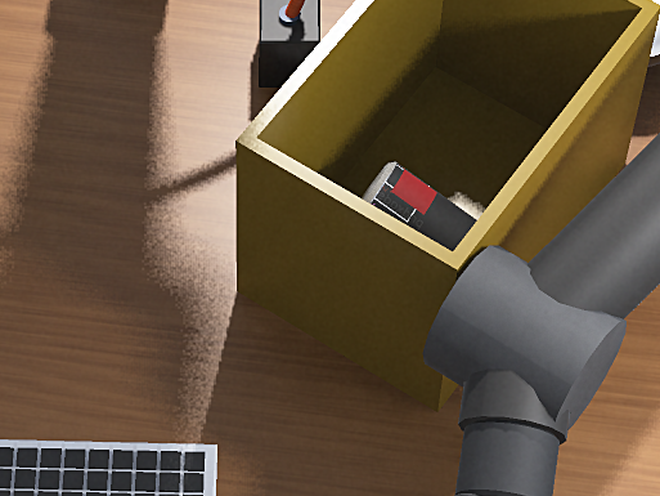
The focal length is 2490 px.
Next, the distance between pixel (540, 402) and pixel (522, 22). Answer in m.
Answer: 0.4
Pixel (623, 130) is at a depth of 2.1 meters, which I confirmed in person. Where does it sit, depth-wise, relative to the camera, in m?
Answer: 2.1
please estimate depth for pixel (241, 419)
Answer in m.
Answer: 2
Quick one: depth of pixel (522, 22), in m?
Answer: 2.1
